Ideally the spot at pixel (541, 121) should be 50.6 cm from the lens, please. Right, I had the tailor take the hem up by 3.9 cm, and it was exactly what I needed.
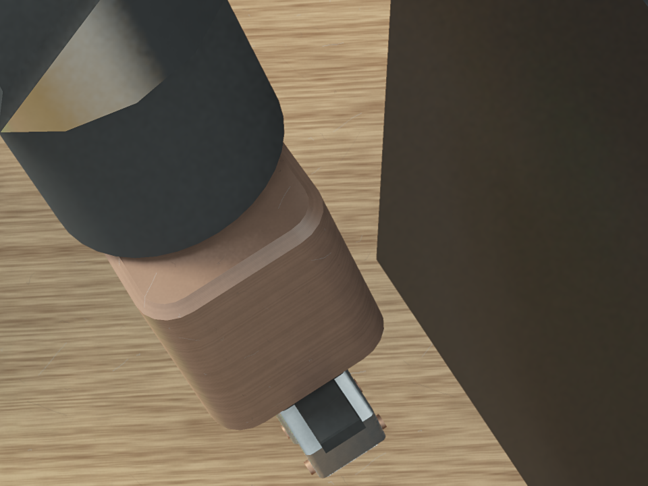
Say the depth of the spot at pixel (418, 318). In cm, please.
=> 81.1 cm
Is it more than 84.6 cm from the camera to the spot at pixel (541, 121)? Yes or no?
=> no
